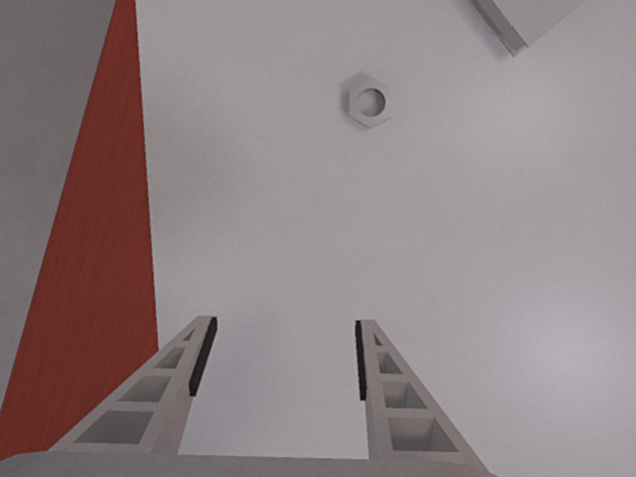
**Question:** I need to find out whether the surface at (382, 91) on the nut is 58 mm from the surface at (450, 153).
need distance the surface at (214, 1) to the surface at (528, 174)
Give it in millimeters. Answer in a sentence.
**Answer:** The segment joining the surface at (214, 1) and the surface at (528, 174) has a length of 164 mm.

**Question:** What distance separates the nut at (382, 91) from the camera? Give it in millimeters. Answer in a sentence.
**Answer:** Along the camera's viewing axis, the nut at (382, 91) is 259 mm out.

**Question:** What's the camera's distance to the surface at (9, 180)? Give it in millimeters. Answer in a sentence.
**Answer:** The surface at (9, 180) is at a depth of 1219 mm.

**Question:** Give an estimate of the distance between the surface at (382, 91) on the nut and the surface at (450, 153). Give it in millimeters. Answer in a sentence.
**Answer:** In the real scene, the surface at (382, 91) on the nut and the surface at (450, 153) are separated by 43 mm, point to point.

